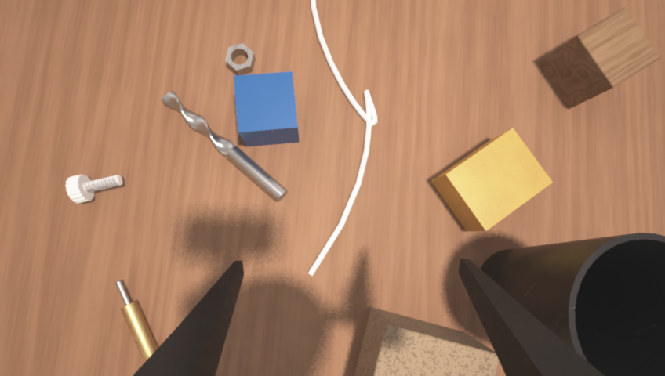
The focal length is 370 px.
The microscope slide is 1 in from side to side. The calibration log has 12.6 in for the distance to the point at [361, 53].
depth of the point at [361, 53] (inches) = 12.6
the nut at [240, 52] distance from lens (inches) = 12.1
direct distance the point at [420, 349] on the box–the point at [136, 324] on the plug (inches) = 8
